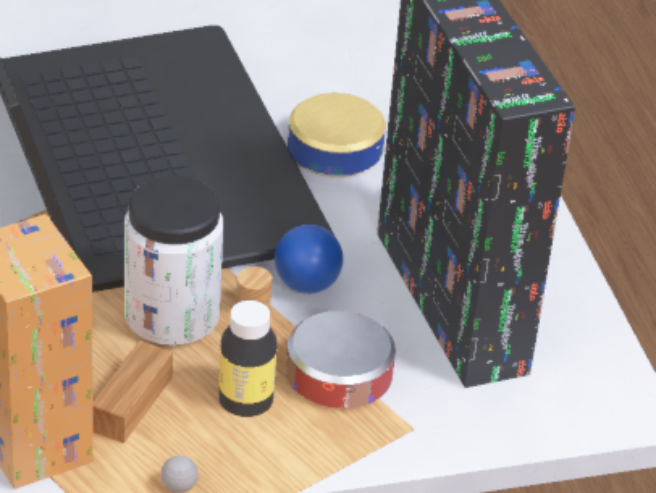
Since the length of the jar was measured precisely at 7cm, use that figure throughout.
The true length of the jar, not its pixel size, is 7cm.
